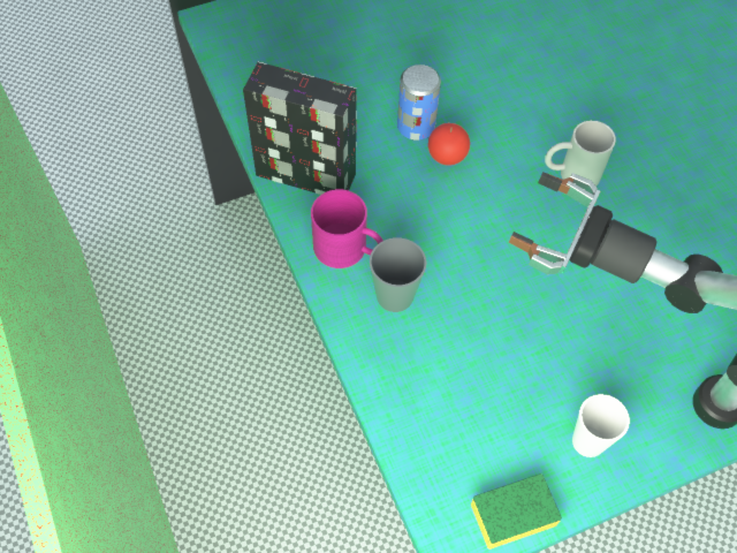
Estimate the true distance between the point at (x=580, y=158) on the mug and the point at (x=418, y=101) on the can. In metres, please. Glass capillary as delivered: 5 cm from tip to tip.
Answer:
0.28 m.
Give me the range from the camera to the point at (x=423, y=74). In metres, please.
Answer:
1.47 m.
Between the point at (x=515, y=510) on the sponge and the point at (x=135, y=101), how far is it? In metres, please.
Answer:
1.65 m.
